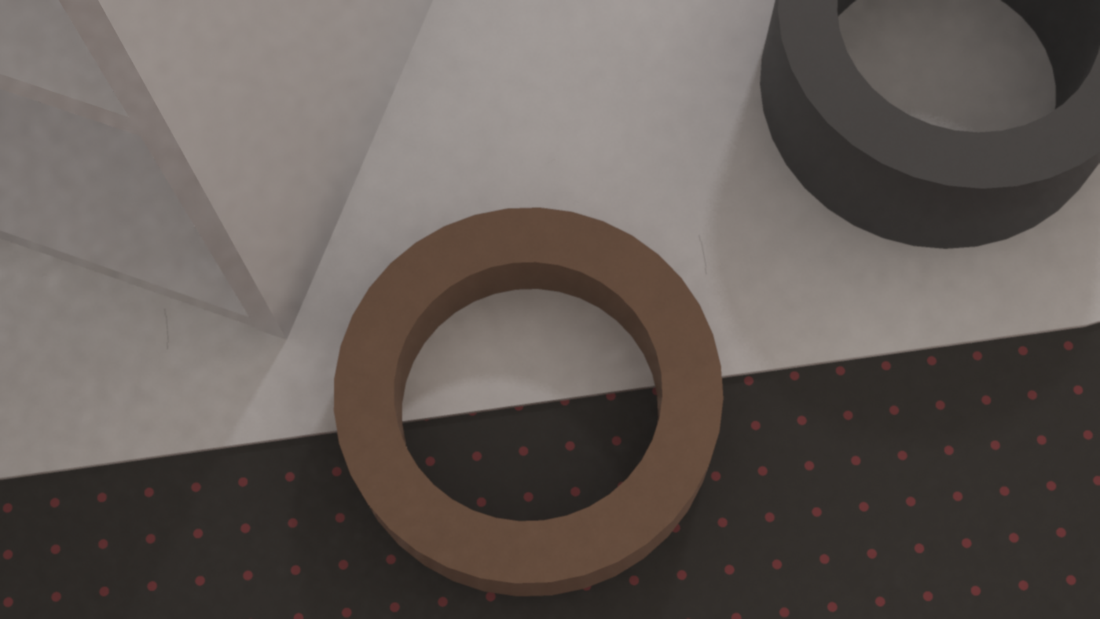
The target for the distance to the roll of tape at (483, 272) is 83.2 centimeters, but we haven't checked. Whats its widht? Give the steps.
Depth ≈ 46.4 cm
Opposite edges: (343, 339), (709, 461)
Size in the image = √((709 - 343)² + (461 - 339)²) = 386 px
Focal length ≈ 1650 px
True size = depth × size in the image / focal length = 46.4 × 386 / 1650 = 10.9 cm
